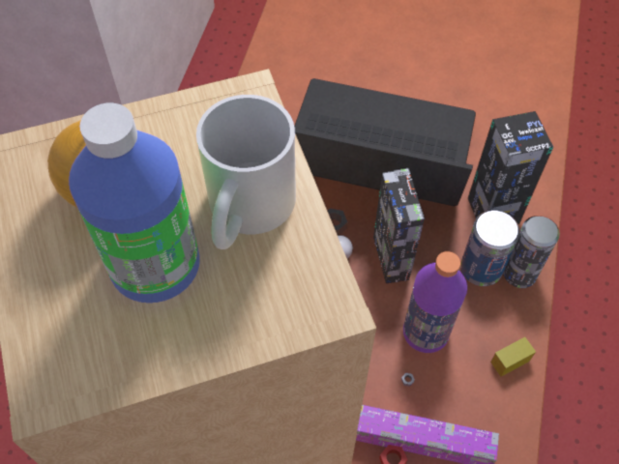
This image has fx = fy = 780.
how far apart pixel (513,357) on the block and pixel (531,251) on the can 0.152m
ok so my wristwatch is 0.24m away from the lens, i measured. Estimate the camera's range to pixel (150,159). 0.463m
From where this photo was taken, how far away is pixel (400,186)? 1.083m
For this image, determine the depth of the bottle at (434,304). 1.016m
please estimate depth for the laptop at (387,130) 1.346m
